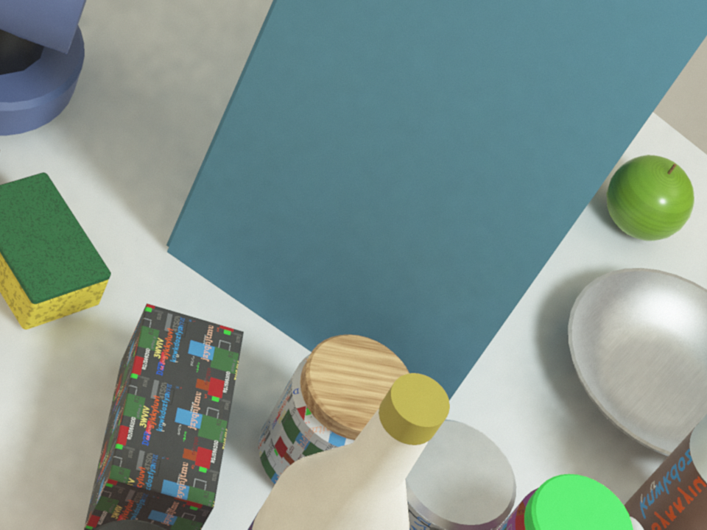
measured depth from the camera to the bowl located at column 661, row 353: 137 centimetres.
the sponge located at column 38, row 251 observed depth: 119 centimetres.
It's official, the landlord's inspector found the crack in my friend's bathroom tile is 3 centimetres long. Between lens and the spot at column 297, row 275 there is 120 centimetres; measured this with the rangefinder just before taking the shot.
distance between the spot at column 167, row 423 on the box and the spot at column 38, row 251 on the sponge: 16 centimetres.
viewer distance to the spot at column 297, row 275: 120 centimetres.
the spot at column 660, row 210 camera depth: 137 centimetres.
